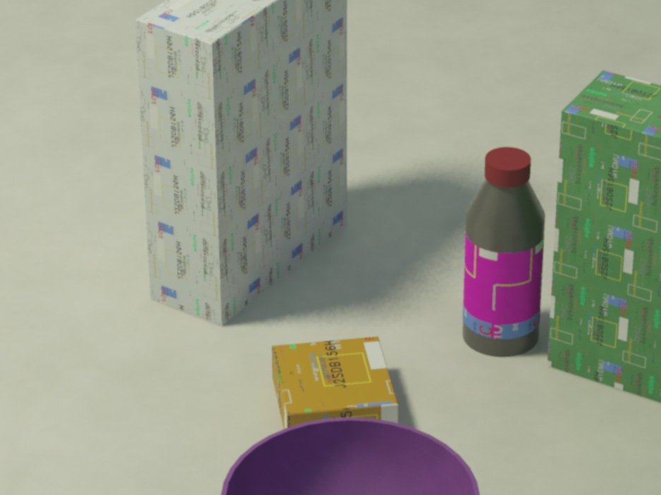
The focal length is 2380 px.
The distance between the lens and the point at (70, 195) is 1.78 meters.
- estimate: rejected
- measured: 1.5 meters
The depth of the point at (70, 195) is 1.5 meters.
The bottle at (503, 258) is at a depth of 1.31 meters.
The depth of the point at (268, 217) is 1.39 meters.
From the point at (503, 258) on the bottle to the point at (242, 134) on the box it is 0.16 meters.
